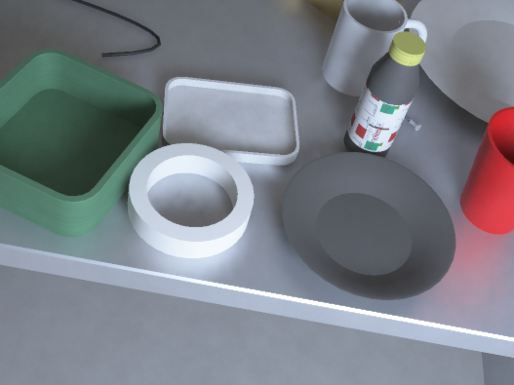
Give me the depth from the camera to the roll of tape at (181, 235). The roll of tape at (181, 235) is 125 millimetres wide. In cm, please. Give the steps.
True size ≈ 12.5 cm (from the question)
Edges: (128, 200), (253, 200)
Apparent size = 253 − 128 = 125 px
Focal length ≈ 770 px
Distance = focal length × true size / apparent size = 770 × 12.5 / 125 = 77.0 cm
